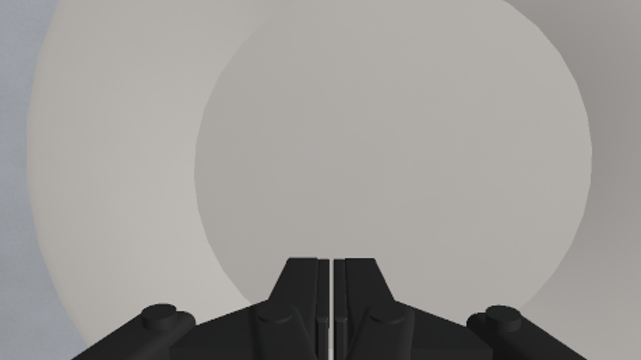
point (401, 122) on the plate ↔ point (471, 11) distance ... 4.2 cm
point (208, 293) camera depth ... 22.9 cm
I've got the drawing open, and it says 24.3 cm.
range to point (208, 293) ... 24.3 cm
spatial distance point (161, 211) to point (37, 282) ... 6 cm
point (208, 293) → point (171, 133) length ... 6.2 cm
